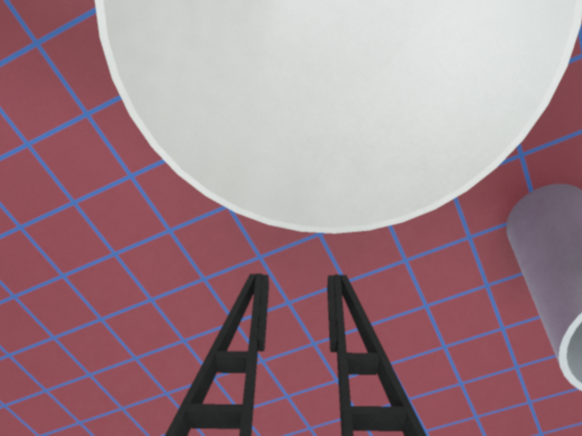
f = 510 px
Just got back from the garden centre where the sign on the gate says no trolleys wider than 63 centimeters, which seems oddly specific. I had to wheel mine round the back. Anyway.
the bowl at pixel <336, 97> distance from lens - 25.2 centimeters
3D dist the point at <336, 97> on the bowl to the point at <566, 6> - 10.4 centimeters
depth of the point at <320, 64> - 24.4 centimeters
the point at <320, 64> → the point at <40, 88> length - 14 centimeters
